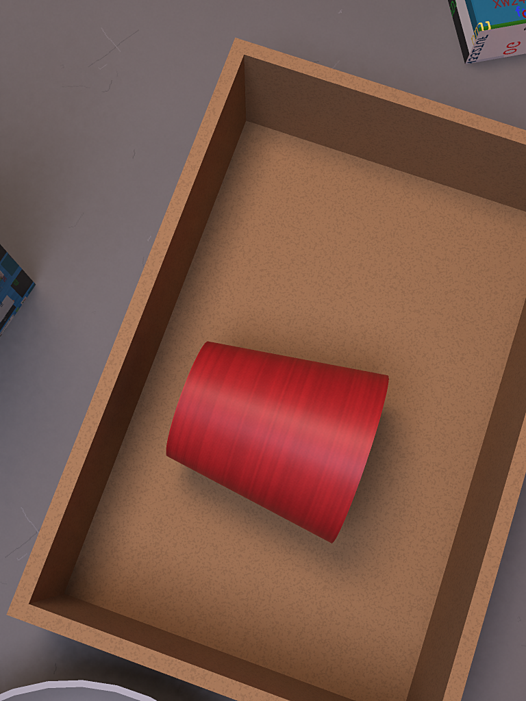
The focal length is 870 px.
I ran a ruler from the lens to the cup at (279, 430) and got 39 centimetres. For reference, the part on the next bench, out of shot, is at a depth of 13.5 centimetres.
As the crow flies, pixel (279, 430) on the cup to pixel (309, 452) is 1.7 centimetres.
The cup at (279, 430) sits 39 centimetres from the camera.
